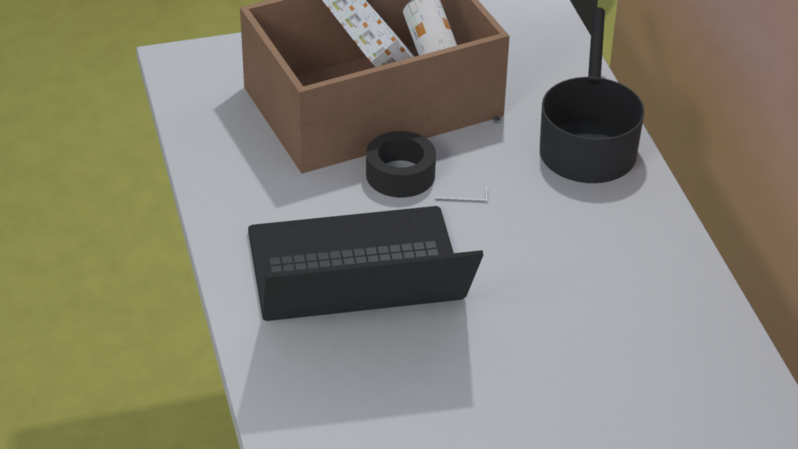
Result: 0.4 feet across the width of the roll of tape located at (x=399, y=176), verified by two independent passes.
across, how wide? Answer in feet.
0.4 feet
